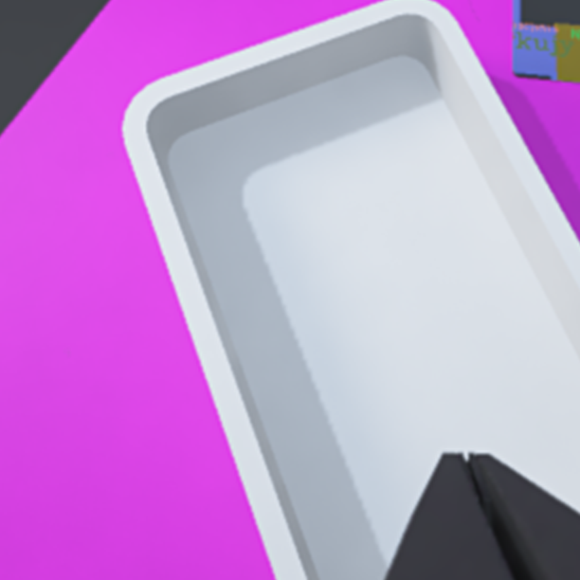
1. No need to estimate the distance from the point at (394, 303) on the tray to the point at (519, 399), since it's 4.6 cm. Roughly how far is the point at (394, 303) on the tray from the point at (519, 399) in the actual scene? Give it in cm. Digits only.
4.6
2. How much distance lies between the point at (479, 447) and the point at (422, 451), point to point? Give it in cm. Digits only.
1.7
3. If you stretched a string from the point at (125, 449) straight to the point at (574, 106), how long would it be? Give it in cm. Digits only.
18
